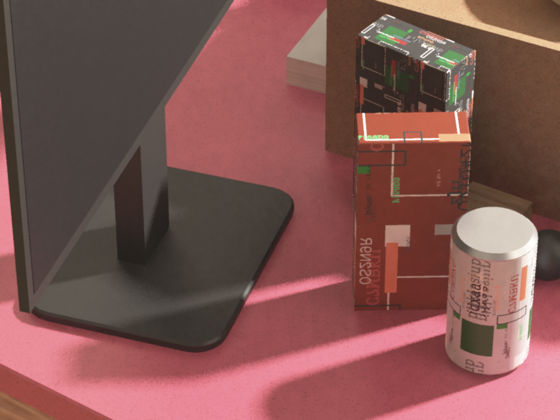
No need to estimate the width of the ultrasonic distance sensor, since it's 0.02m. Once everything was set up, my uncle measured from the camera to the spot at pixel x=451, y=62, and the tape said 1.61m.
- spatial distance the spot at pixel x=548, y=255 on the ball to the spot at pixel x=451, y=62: 0.15m
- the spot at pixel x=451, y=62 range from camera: 1.61m
